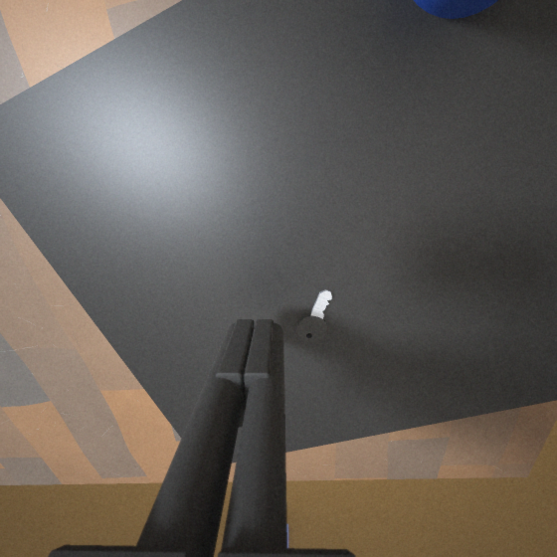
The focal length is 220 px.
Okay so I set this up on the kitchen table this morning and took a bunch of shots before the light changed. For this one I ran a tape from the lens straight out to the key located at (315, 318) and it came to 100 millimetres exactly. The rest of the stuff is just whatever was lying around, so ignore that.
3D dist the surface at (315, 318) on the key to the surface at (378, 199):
56 millimetres
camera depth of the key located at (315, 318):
100 millimetres
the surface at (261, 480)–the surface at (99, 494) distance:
2048 millimetres
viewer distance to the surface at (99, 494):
1272 millimetres
